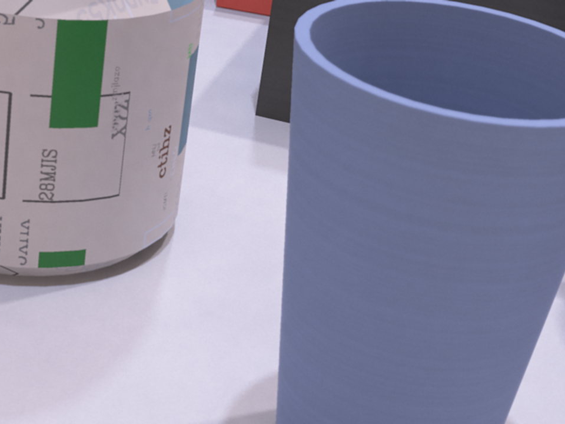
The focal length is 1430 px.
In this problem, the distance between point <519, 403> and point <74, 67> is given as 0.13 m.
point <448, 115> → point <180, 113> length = 0.132 m
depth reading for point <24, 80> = 0.326 m
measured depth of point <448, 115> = 0.24 m
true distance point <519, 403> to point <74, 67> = 0.13 m
